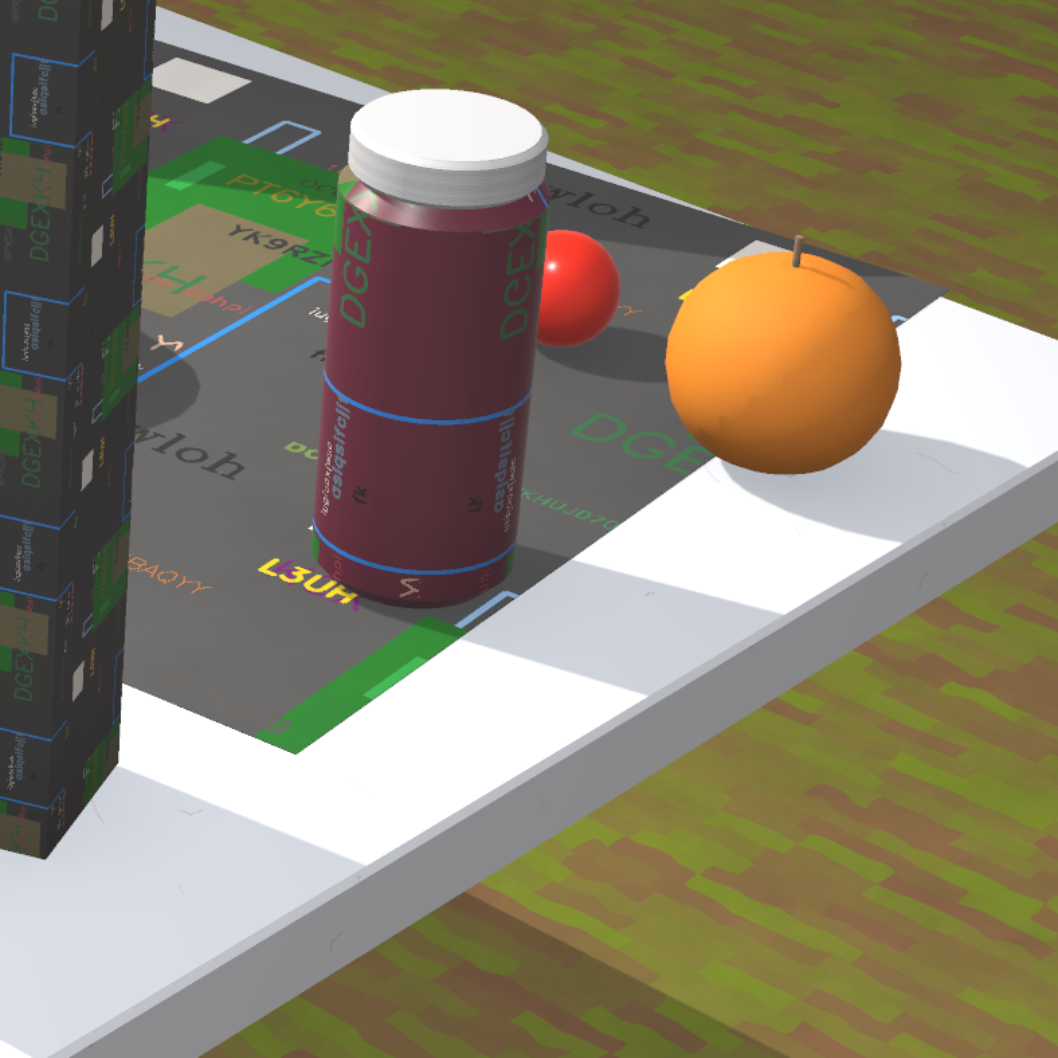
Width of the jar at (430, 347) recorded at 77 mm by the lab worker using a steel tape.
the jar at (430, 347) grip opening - 77 mm
